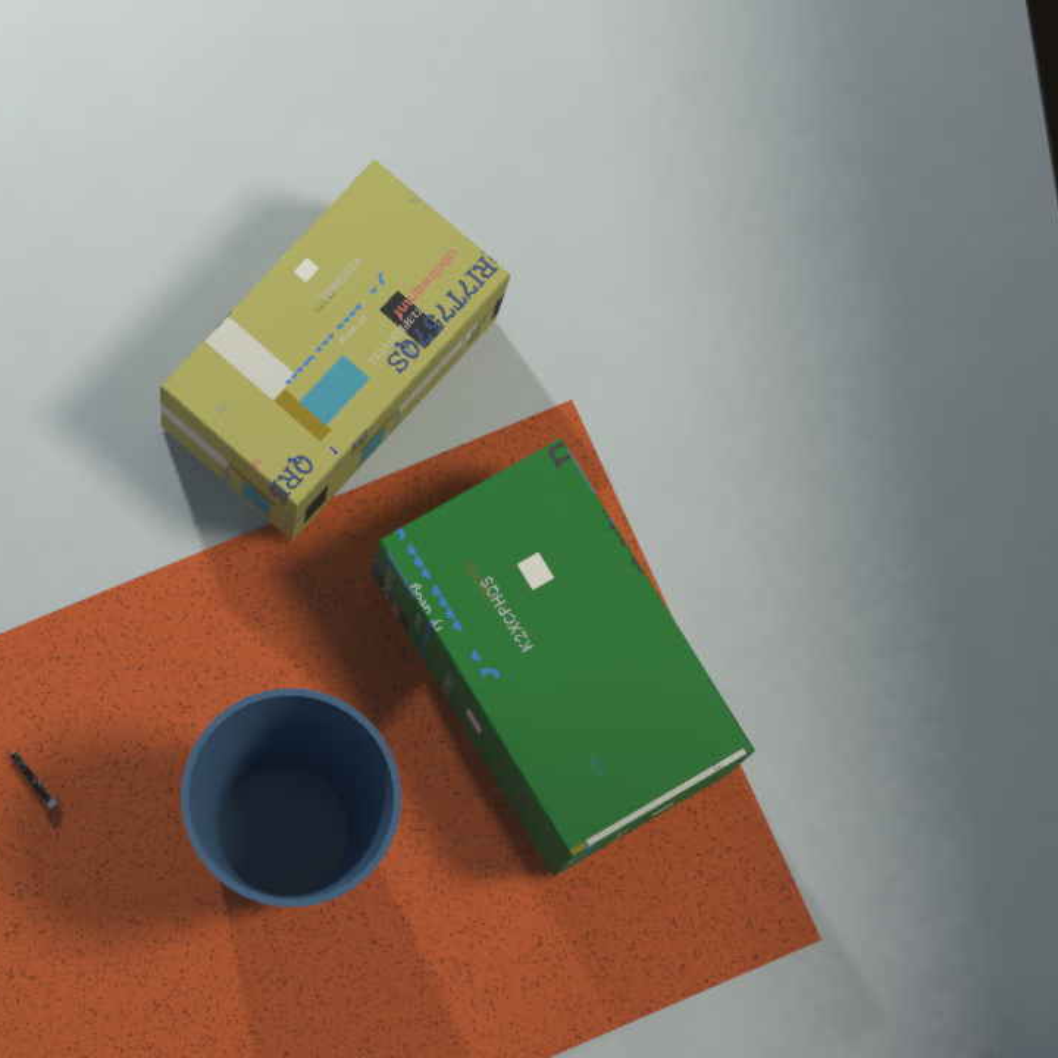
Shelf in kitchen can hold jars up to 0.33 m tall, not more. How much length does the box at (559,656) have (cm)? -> 15 cm
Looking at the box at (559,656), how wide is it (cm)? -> 10 cm
